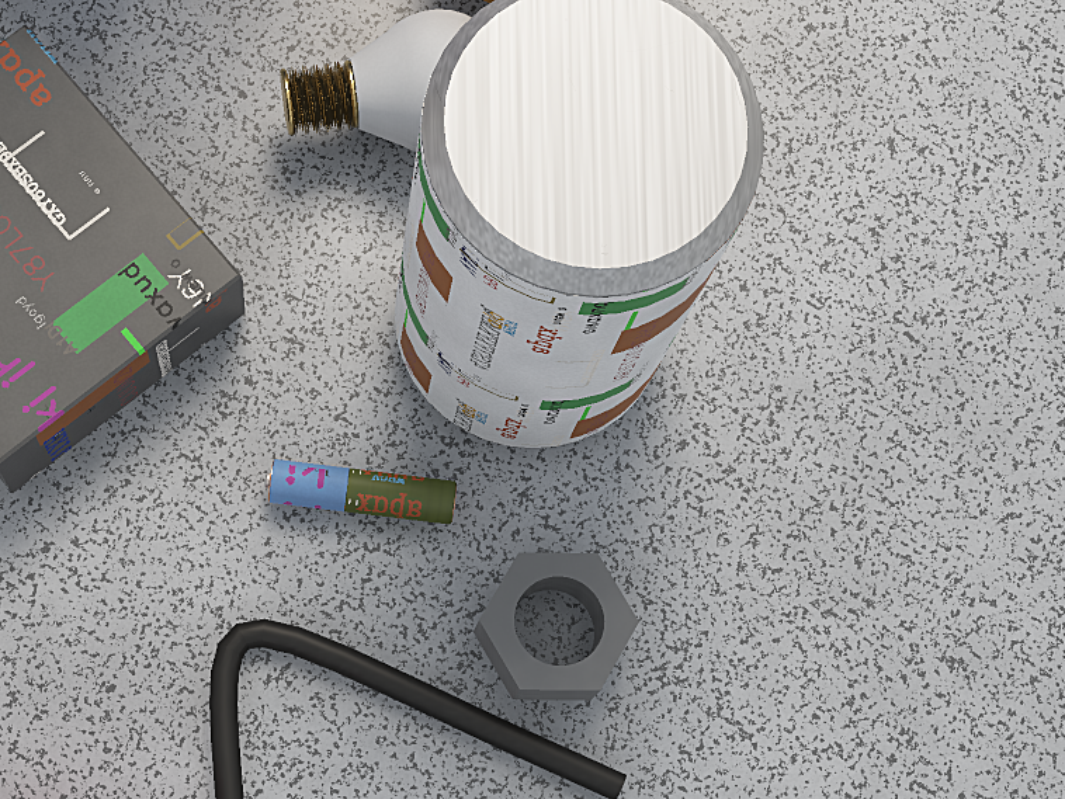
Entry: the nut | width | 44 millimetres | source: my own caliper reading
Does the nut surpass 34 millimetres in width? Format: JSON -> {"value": true}
